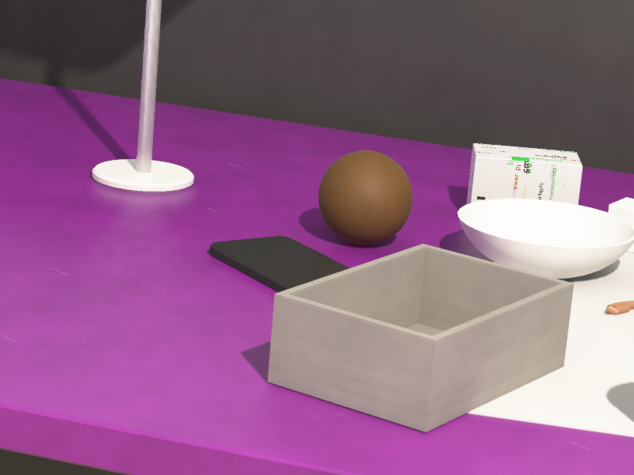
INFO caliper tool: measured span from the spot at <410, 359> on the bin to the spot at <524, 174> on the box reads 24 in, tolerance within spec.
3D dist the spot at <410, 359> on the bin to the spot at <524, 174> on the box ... 24 in
